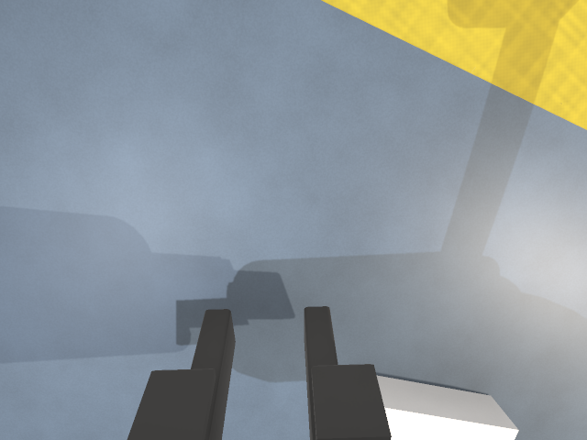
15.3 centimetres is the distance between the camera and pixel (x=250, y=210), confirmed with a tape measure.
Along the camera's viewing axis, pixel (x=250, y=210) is 15.3 centimetres out.
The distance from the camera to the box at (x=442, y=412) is 16.1 centimetres.
